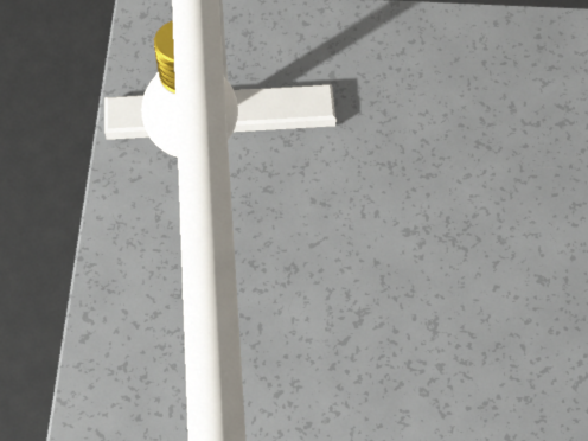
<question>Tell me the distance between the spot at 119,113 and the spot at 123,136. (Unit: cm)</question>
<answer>I'd say 1.7 cm.</answer>
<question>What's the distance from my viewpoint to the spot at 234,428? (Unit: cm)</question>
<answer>Looks like 27 cm.</answer>
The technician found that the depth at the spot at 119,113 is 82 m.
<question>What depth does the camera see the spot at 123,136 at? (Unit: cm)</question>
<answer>81.7 cm.</answer>
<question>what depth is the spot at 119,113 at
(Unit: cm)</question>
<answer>82 m can't be right. It looks like about 81.7 cm.</answer>
